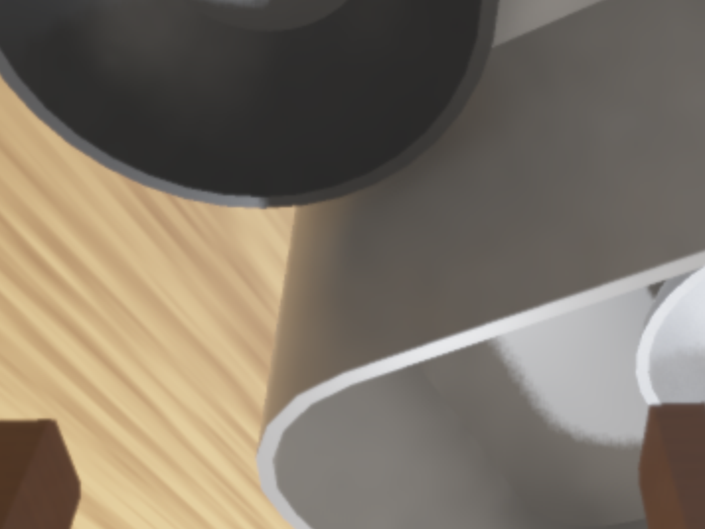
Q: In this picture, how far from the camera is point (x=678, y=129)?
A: 0.16 meters
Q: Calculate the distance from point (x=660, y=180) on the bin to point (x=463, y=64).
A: 0.043 meters
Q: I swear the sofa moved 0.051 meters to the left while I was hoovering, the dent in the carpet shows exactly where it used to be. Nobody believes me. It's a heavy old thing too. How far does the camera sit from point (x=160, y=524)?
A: 0.35 meters
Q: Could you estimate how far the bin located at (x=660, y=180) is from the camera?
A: 0.154 meters
